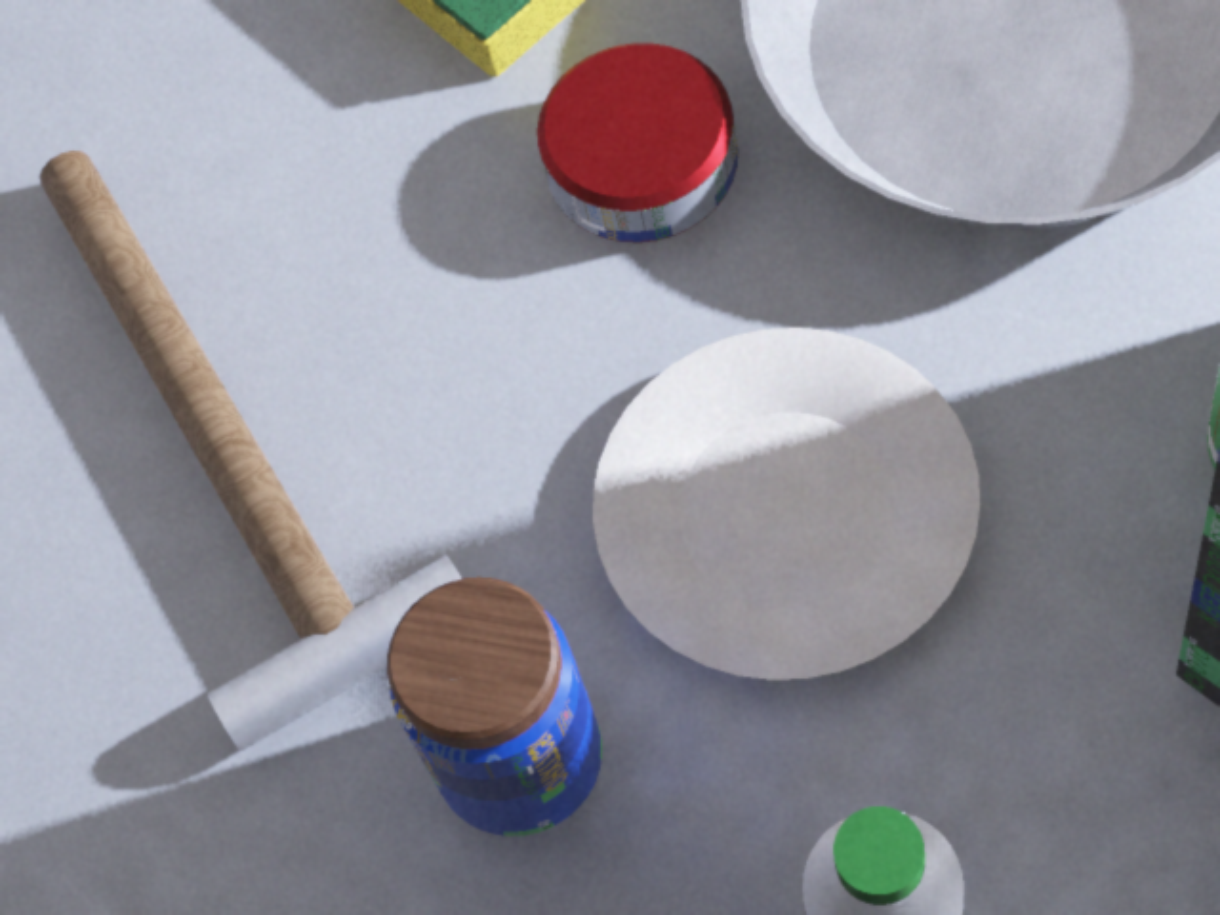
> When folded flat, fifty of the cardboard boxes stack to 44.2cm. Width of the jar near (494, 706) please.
About 6.5cm.
